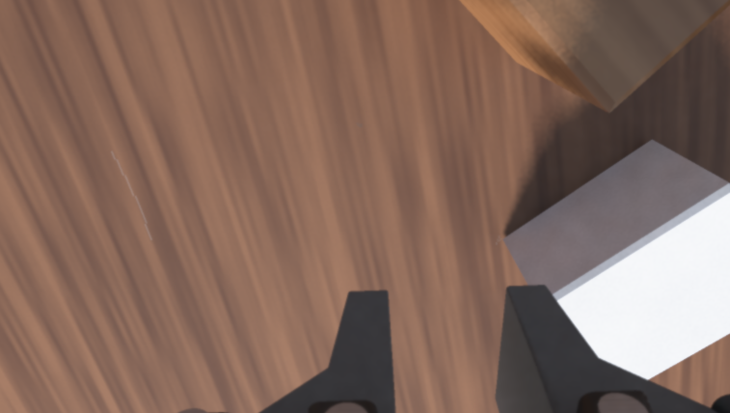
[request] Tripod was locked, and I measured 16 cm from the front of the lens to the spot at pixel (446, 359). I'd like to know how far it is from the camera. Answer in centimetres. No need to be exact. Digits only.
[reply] 16
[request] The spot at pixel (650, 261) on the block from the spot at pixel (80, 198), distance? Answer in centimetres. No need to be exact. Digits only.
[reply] 13
